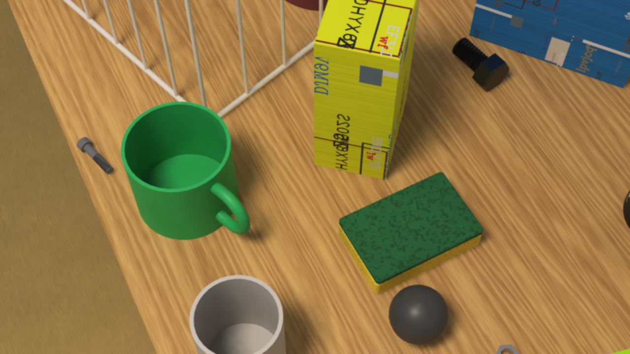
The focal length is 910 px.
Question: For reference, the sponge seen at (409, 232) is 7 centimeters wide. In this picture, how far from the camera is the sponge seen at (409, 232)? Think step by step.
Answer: True span = 7.0 cm (your figure)
Endpoints: (392, 194), (429, 268)
Span in pixels = sqrt((429 - 392)**2 + (268 - 194)**2) = 83 px
Distance from the camera = focal length * true span / span in pixels = 910 * 7.0 / 83 = 76.7 cm
